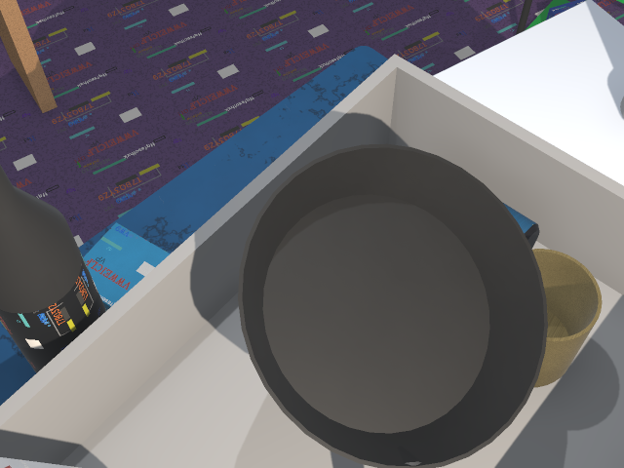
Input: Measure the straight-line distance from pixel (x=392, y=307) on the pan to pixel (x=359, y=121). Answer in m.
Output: 0.212 m
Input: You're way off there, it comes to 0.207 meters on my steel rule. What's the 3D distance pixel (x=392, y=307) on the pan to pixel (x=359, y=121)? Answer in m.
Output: 0.207 m
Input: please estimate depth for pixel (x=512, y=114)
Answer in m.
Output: 0.876 m
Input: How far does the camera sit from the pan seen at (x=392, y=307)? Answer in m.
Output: 0.621 m
